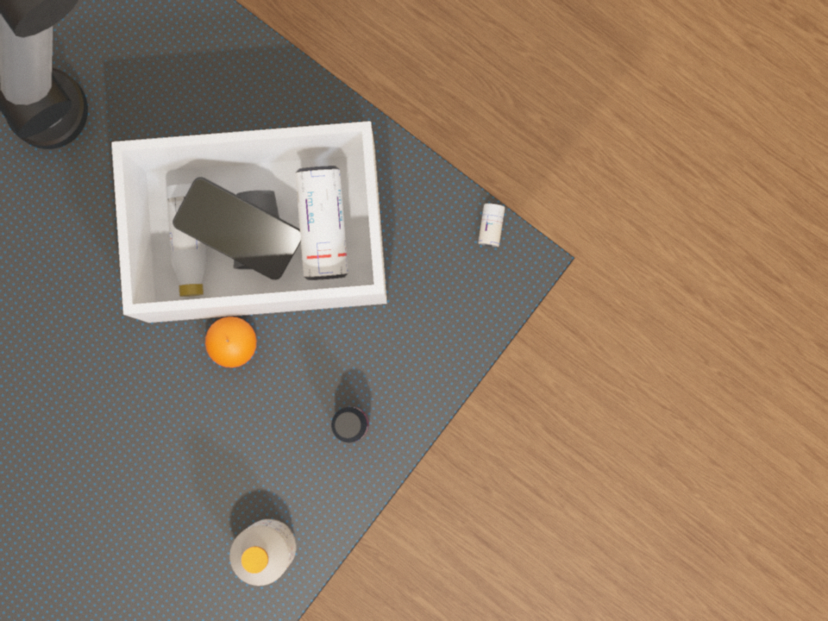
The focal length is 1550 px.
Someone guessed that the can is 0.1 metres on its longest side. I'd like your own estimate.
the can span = 0.13 metres
